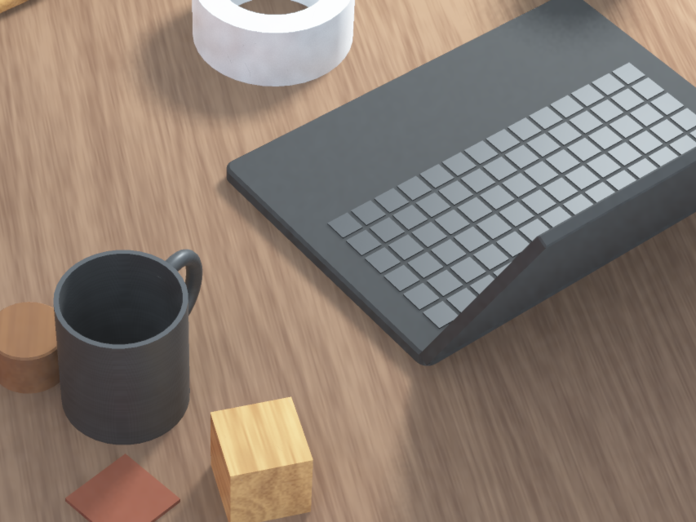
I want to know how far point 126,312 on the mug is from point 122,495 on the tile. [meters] 0.12 m
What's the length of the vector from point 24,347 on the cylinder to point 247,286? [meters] 0.16 m
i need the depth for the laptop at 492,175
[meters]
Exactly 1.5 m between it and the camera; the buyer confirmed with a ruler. 1.5 m
